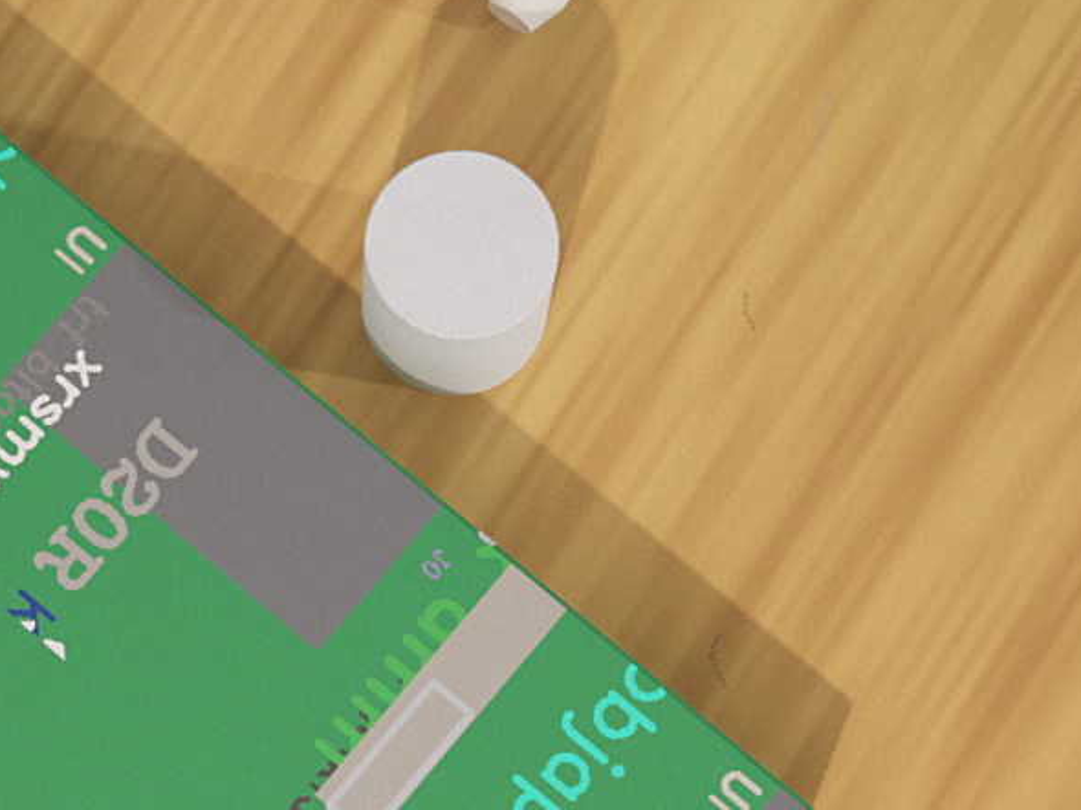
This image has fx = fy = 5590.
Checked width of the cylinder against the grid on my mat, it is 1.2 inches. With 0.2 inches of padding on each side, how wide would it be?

1.6 inches.

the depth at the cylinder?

35.2 inches.

